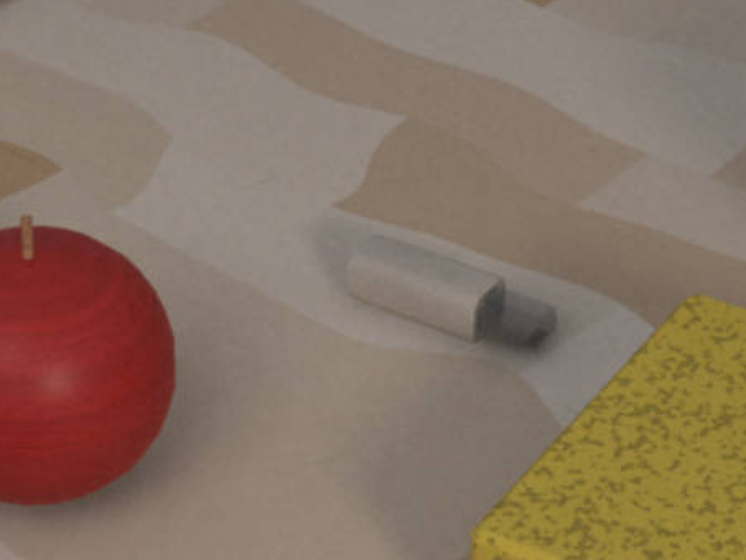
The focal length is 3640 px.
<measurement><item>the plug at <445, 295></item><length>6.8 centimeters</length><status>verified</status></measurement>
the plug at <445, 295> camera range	112.8 centimeters
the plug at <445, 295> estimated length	6.8 centimeters
